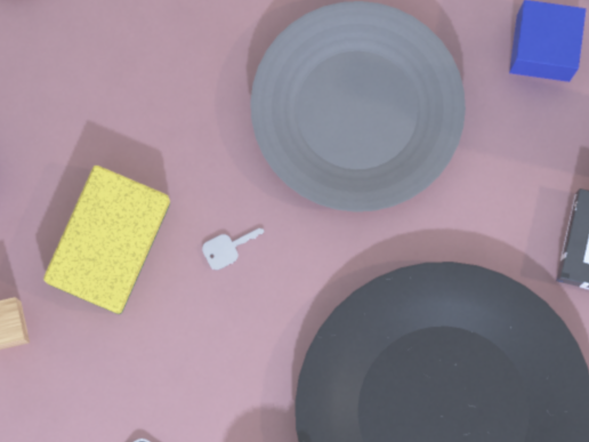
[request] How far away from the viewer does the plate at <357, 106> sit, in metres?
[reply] ~1.65 m
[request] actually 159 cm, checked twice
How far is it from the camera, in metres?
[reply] 1.59 m
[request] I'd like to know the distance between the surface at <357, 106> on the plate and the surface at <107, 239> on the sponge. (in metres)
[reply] ~0.24 m
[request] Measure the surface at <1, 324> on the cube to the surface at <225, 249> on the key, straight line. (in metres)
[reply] ~0.19 m
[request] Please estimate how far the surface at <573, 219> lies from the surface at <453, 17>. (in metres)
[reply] ~0.2 m
